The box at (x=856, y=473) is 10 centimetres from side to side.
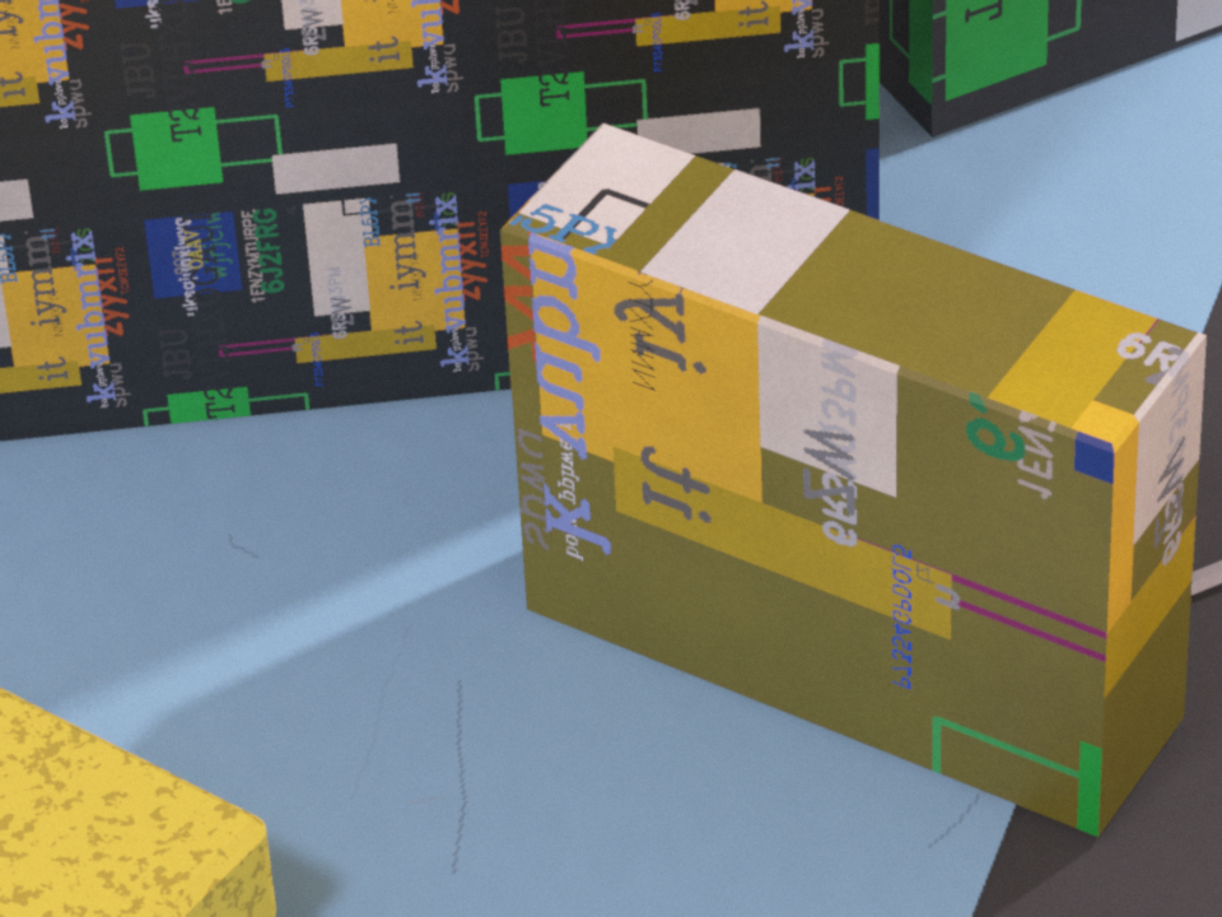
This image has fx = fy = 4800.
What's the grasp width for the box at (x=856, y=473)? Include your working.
Actual size = 10.0 cm (from the question)
So the width is 10.0 cm.
